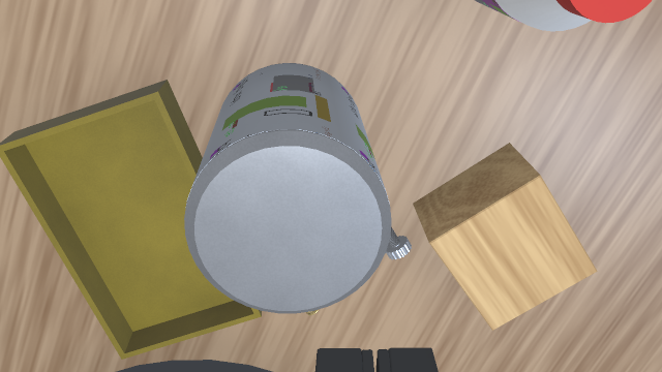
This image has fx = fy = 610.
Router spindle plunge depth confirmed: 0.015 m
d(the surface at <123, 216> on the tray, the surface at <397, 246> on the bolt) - 0.15 m
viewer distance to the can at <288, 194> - 0.21 m
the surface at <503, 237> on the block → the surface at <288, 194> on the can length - 0.13 m
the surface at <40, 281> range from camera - 0.34 m
